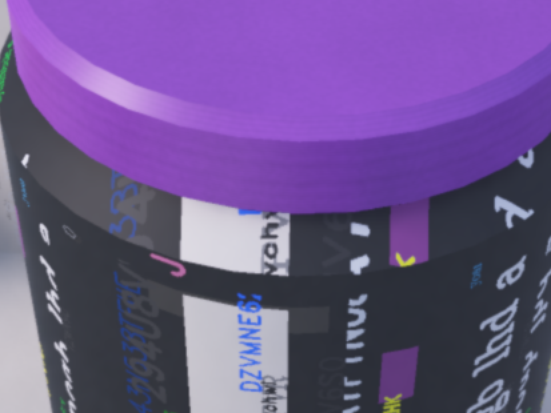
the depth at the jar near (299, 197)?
Roughly 0.155 metres

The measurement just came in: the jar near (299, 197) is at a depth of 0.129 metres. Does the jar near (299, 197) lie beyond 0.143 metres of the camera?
No

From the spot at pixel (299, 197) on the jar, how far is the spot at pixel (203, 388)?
Roughly 0.029 metres

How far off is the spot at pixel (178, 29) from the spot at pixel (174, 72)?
Roughly 0.007 metres

